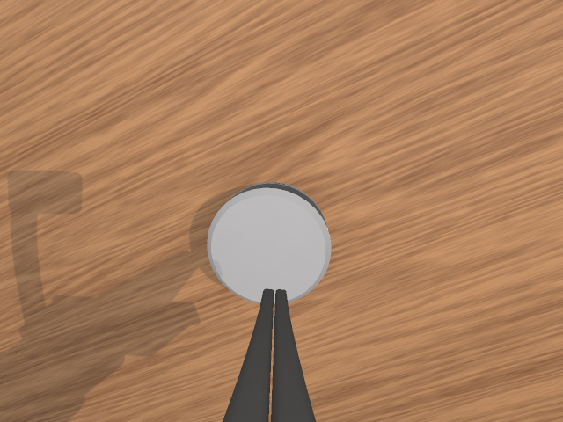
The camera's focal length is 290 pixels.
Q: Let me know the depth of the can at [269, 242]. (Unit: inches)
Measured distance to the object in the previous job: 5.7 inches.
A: 8 inches.
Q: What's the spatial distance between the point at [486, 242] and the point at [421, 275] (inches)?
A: 2 inches.
